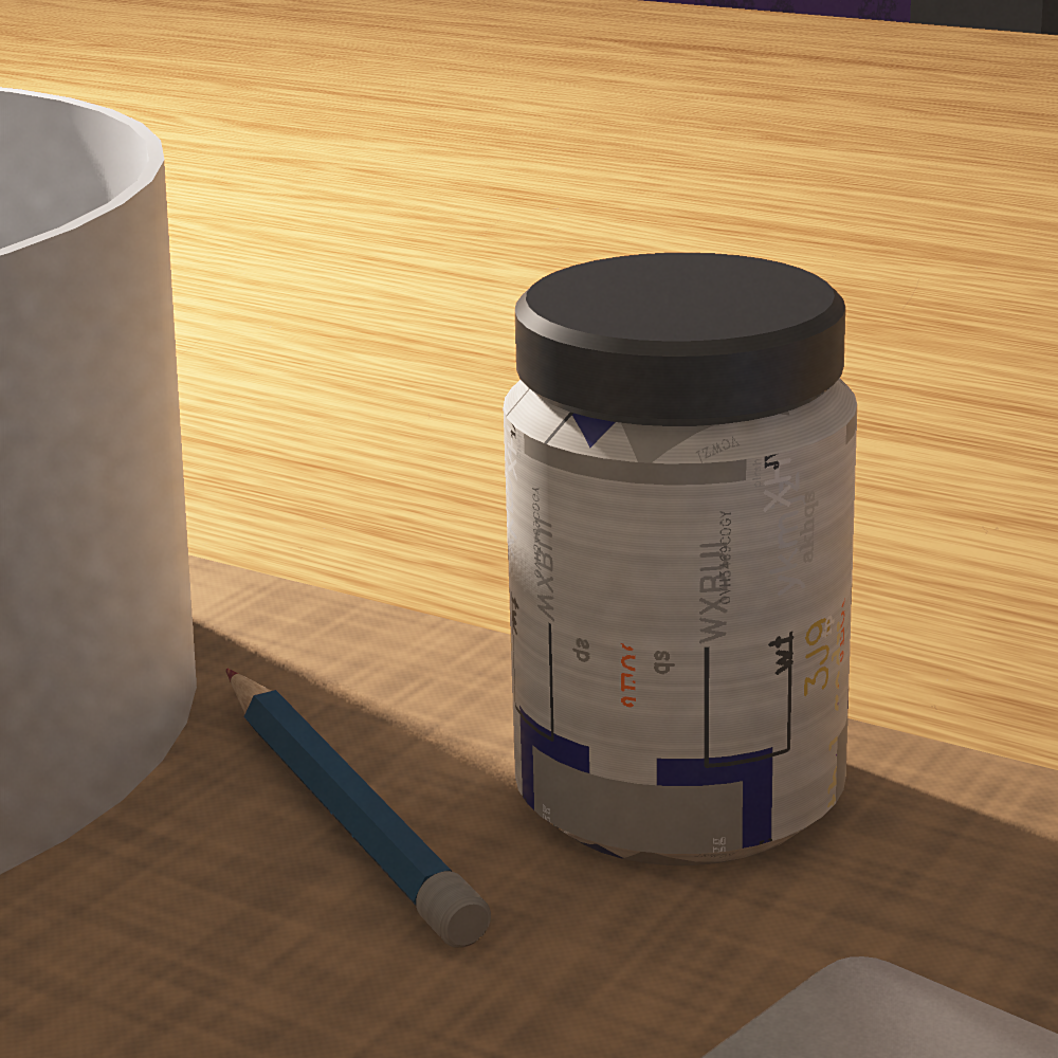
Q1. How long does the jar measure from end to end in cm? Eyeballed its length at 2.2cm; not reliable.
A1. 11.2cm

